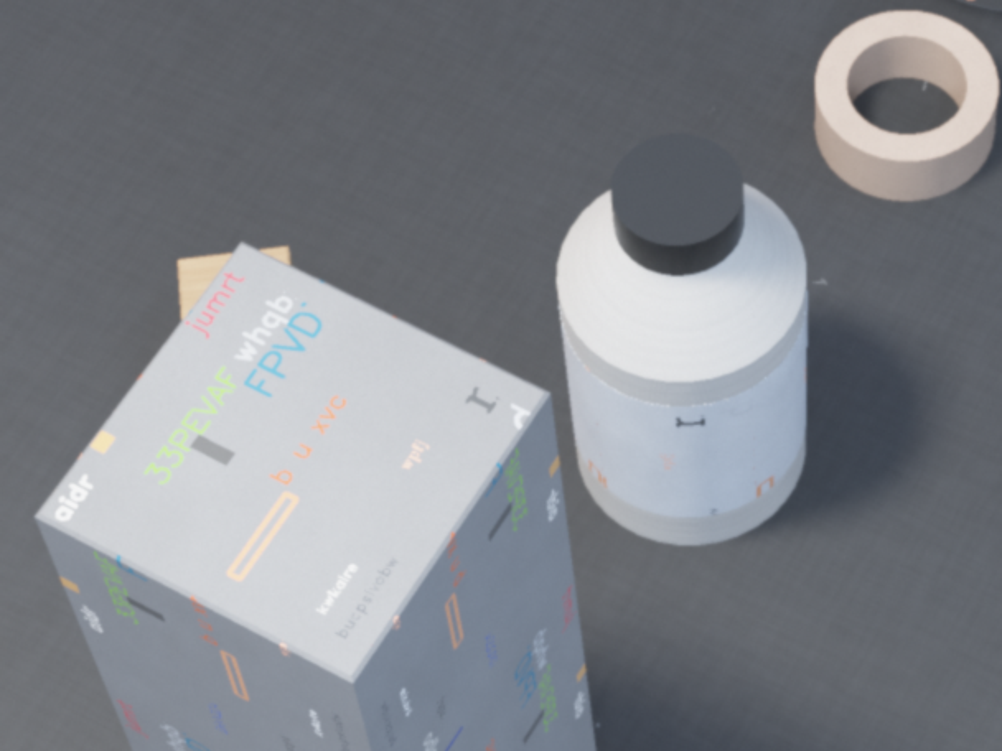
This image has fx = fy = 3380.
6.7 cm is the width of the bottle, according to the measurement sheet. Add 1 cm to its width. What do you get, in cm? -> 7.7 cm
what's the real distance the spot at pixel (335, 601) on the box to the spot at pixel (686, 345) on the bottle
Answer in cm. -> roughly 20.7 cm
